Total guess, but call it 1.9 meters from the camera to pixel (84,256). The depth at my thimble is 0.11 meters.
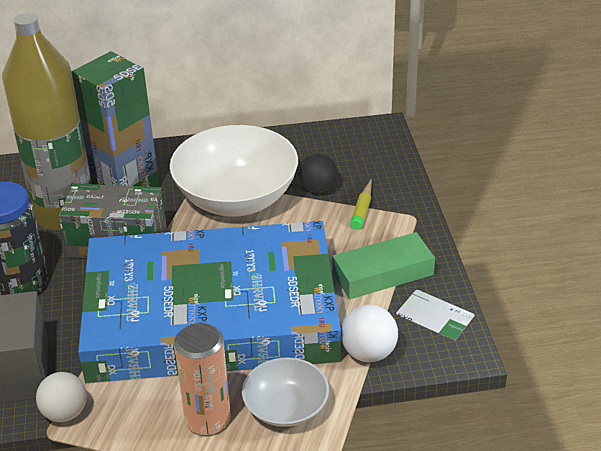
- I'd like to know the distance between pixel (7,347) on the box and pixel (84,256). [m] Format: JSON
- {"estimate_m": 0.26}
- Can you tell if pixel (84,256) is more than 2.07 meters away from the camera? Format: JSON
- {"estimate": false}
